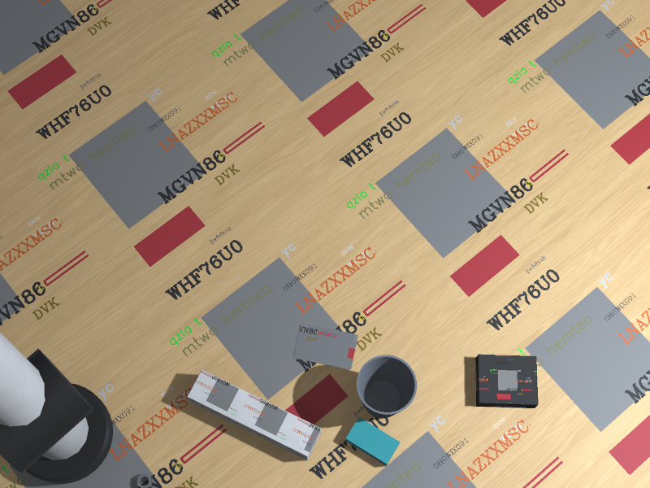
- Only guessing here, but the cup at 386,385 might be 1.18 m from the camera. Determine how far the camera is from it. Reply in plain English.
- Maybe 1.52 m.
